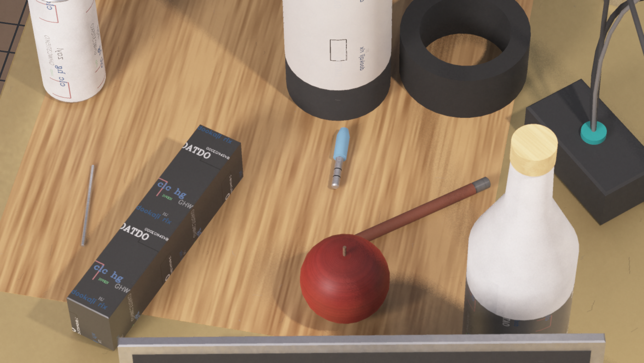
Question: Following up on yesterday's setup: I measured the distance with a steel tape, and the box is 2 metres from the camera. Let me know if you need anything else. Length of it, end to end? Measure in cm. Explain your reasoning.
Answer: Depth ≈ 200.0 cm (your figure)
Edges: (82, 335), (229, 137)
Size in pixels = √((229 − 82)² + (335 − 137)²) = 247 px
Focal length ≈ 2170 px
Physical size = depth × size in pixels ÷ focal length = 200.0 × 247 ÷ 2170 = 22.8 cm
